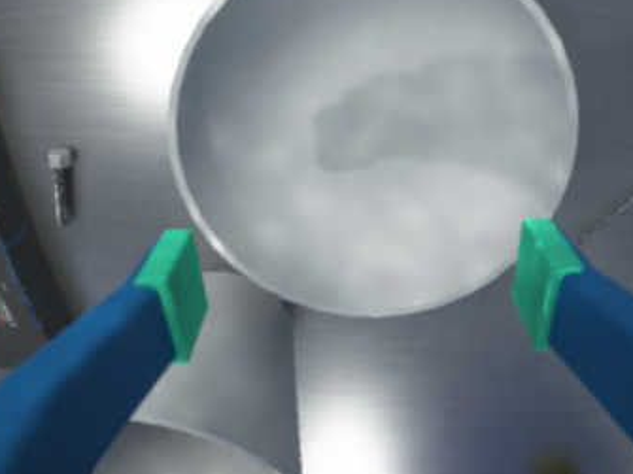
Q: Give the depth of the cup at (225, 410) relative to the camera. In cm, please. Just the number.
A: 14.6
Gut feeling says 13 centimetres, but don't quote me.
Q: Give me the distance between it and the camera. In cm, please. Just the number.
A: 14.6
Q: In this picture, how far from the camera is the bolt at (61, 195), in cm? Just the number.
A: 20.1
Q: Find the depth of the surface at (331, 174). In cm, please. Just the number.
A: 18.9
